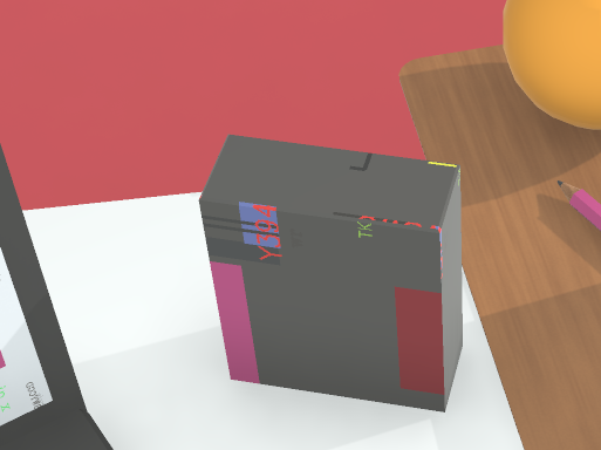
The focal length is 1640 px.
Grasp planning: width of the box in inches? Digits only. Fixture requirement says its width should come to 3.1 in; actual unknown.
3

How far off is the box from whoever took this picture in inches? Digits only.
18.9

